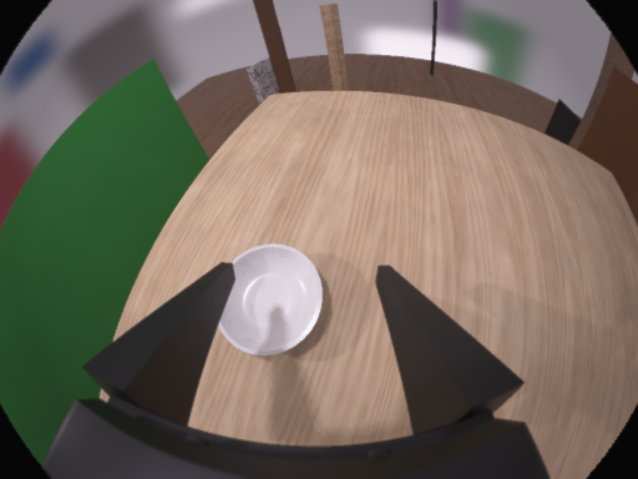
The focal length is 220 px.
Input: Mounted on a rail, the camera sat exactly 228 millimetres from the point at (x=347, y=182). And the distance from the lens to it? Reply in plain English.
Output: The camera is separated from the point at (x=347, y=182) by 228 millimetres.
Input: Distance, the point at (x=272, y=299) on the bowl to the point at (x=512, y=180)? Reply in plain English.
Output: The vector from the point at (x=272, y=299) on the bowl to the point at (x=512, y=180) has a length of 308 millimetres.
